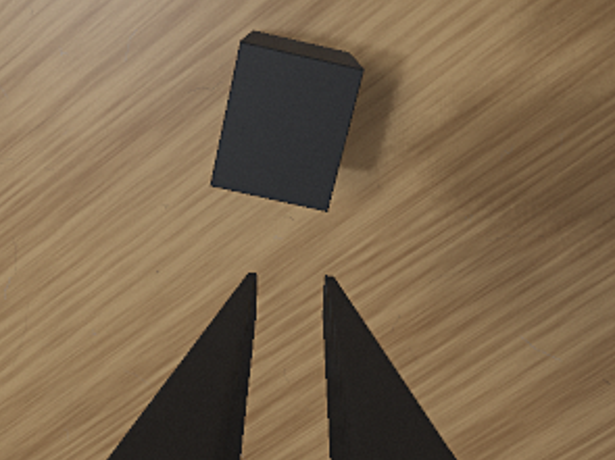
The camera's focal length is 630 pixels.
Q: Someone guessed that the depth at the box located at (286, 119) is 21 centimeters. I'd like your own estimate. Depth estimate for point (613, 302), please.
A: about 38 centimeters
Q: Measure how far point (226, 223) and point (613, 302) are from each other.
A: about 23 centimeters
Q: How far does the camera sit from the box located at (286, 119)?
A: about 26 centimeters
